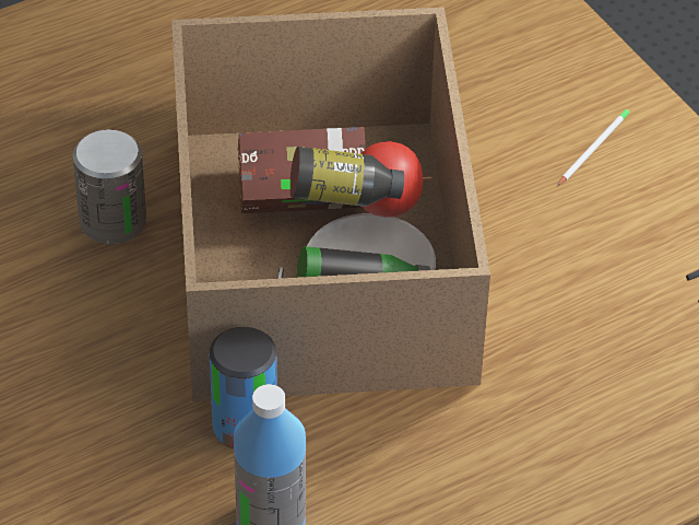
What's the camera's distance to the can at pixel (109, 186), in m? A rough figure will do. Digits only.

2.5

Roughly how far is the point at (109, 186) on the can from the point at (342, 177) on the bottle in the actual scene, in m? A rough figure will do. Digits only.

0.3

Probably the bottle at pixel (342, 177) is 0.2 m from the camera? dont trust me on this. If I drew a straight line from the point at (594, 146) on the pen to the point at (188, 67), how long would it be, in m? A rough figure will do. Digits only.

0.5

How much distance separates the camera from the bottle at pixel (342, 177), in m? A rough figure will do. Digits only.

2.4

